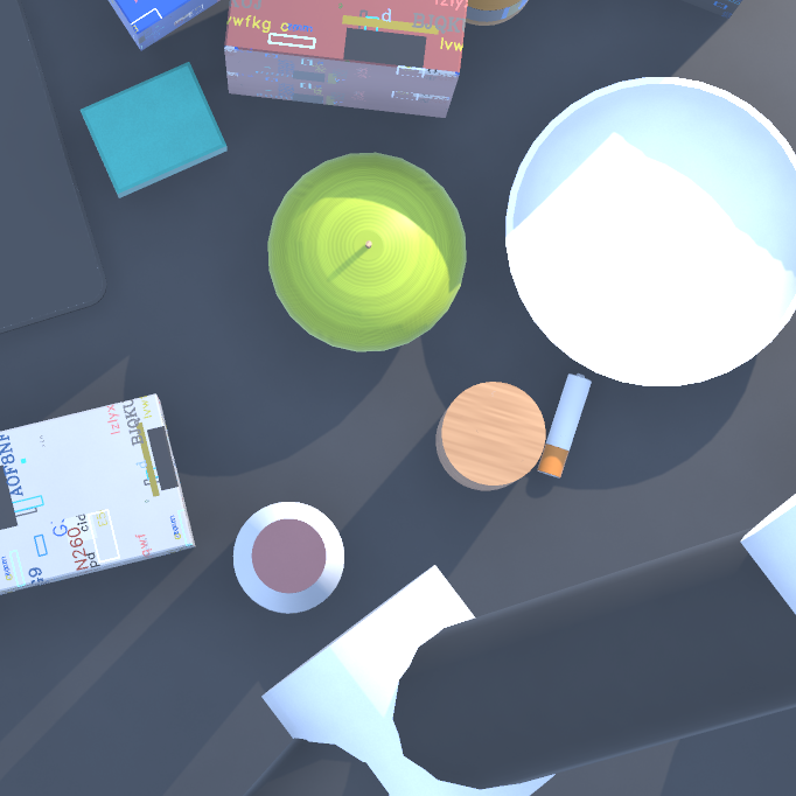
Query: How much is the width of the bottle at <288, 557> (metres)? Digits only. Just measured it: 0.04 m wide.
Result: 0.04
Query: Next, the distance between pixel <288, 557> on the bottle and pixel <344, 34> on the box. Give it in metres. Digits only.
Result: 0.19
